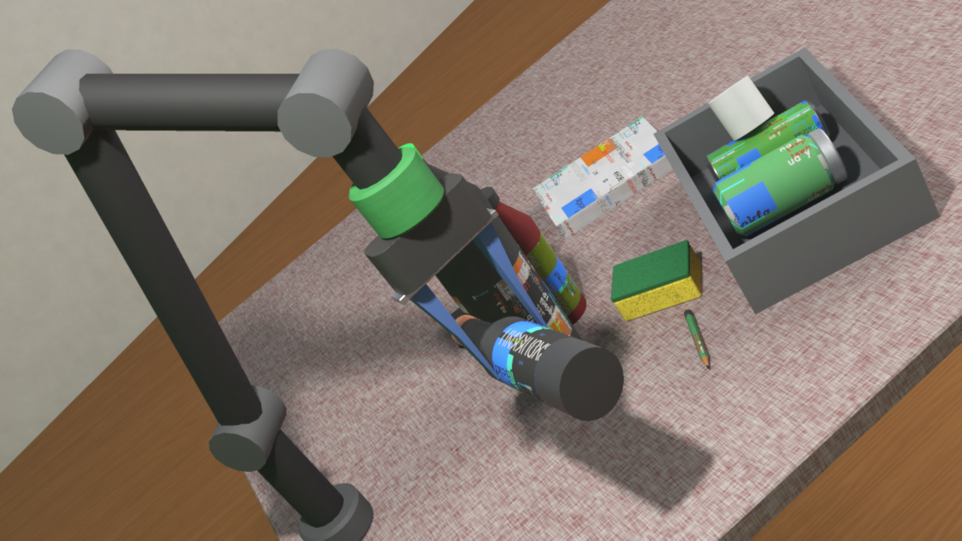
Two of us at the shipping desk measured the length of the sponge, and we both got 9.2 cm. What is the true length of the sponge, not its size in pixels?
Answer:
9.2 cm
